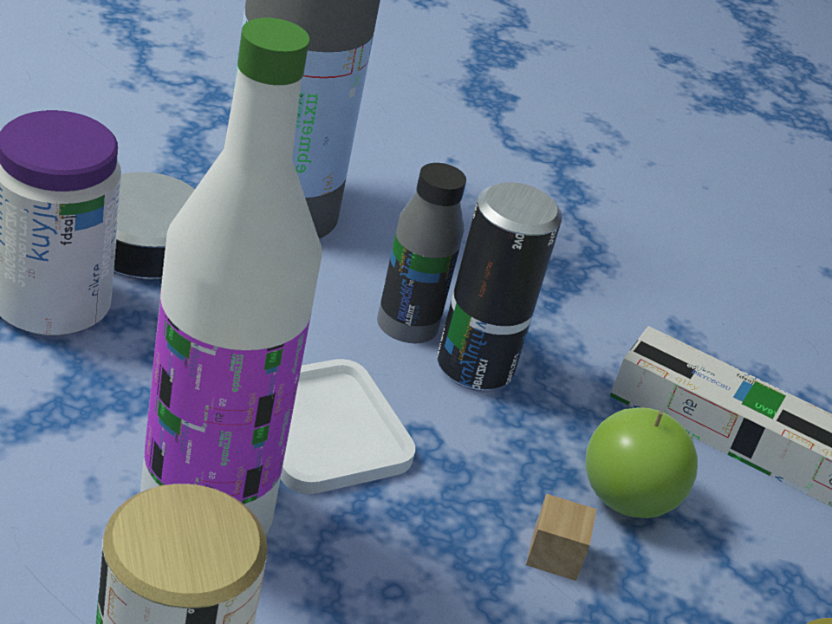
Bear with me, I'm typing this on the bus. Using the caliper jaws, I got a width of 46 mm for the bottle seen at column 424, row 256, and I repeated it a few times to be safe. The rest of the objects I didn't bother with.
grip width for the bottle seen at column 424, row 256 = 46 mm
